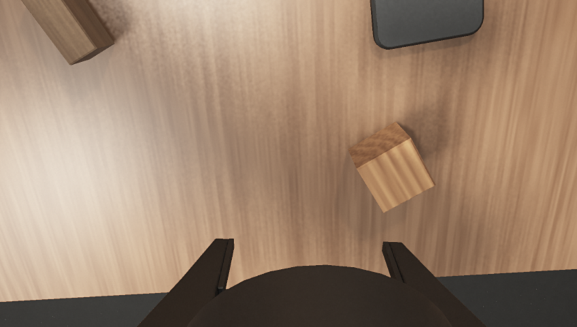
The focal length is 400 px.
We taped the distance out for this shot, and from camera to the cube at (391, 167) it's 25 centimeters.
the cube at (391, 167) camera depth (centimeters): 25
